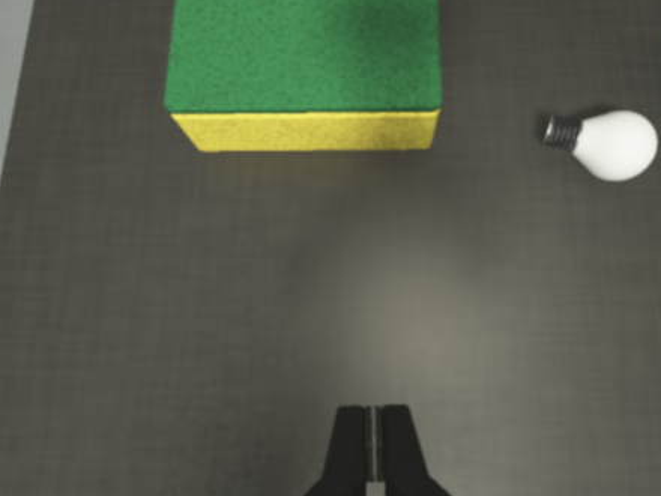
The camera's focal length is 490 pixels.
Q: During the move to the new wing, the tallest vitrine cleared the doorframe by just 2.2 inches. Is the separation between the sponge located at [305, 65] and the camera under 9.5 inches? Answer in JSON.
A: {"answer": true}
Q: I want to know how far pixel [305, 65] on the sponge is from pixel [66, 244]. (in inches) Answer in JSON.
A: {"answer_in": 5.4}
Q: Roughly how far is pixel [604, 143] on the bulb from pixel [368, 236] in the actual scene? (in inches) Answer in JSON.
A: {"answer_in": 4.2}
